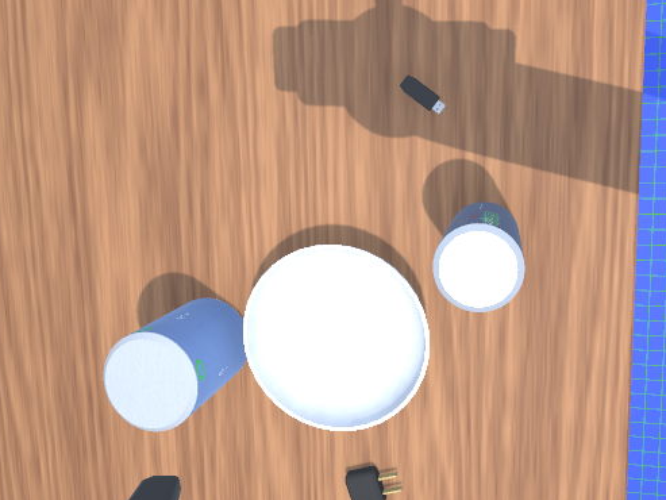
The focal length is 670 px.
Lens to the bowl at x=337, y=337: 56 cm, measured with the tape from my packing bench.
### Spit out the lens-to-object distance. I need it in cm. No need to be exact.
56 cm

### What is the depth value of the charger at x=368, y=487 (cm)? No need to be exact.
56 cm

